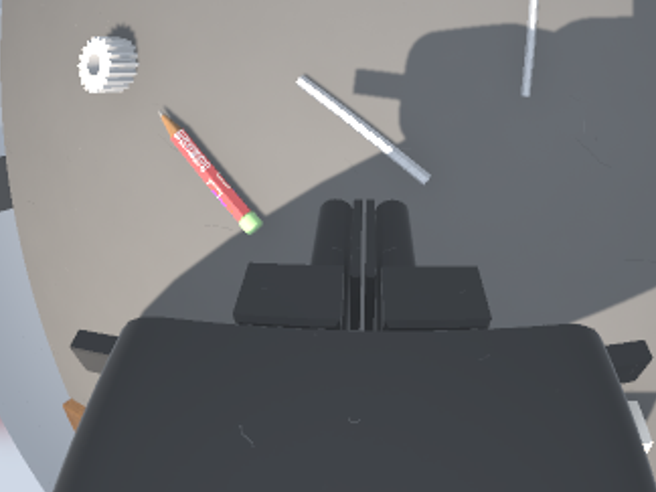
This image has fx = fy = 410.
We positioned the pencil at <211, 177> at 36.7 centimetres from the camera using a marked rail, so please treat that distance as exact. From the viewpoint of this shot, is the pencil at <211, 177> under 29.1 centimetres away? No.
